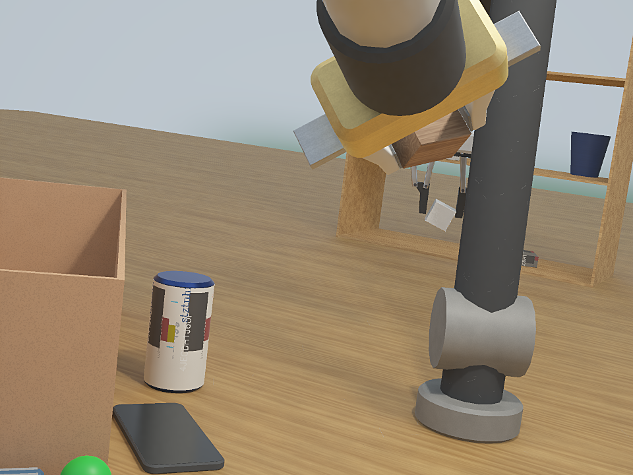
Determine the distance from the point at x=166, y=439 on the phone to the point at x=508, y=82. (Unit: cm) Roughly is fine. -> 49
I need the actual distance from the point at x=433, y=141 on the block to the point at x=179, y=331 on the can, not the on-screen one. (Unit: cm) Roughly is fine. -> 52
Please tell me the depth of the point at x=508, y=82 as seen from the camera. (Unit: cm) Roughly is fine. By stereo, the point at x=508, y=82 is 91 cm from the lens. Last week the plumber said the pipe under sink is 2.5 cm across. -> 91
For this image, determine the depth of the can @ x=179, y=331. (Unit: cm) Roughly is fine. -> 94
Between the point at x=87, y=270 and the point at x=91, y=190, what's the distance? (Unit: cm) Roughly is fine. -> 11
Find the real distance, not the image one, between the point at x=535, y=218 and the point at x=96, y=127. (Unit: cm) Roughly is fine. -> 328
